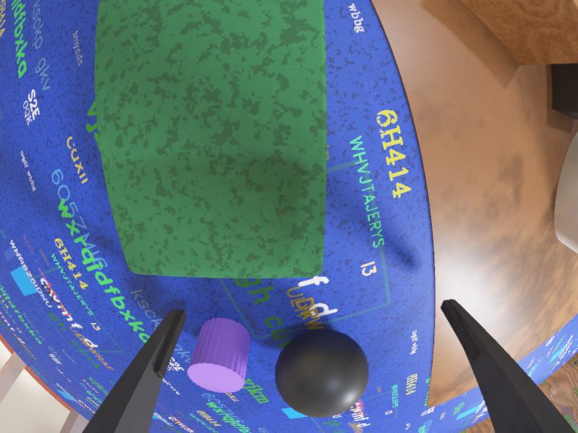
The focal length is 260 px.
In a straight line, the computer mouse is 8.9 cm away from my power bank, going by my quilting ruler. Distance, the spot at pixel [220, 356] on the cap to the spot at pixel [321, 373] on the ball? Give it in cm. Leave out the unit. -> 3.9
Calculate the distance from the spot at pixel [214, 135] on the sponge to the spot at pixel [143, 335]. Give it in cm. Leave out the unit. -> 12.2
